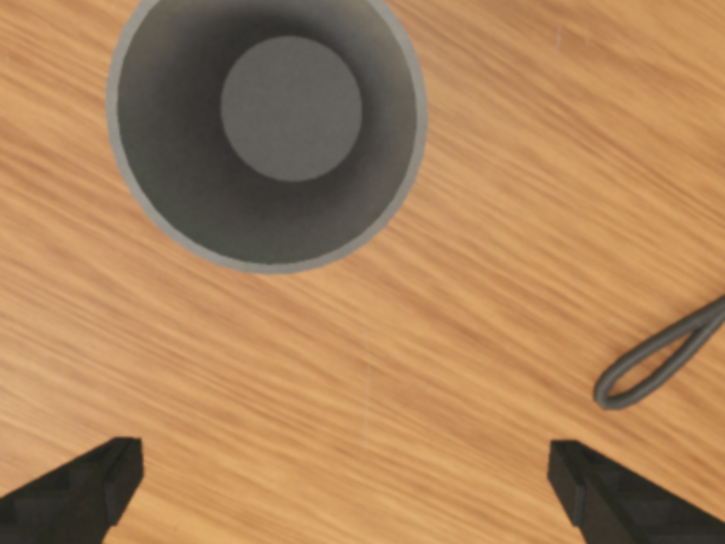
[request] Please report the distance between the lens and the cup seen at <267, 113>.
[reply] 10 in from the camera.
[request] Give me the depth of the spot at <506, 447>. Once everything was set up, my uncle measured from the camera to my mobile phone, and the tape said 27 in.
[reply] Maybe 12 in.
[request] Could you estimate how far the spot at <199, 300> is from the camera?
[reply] It's roughly 11 in from the lens.
